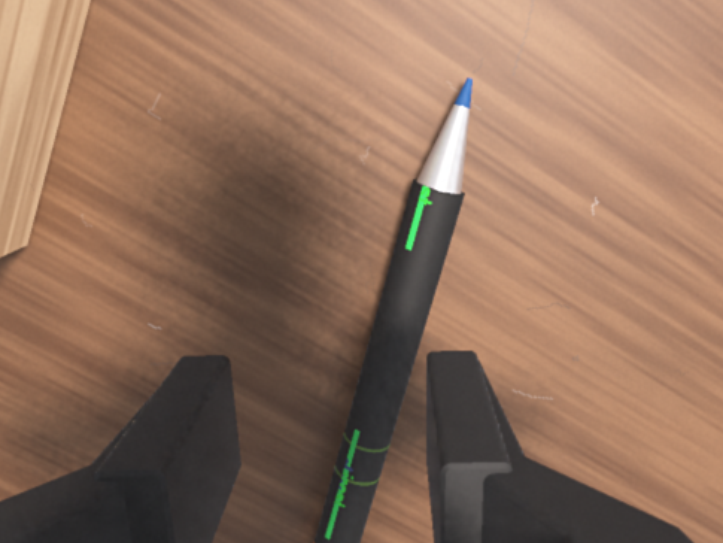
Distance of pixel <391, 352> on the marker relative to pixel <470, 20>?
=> about 0.08 m
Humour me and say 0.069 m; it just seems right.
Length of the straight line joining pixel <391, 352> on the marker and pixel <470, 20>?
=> about 0.08 m
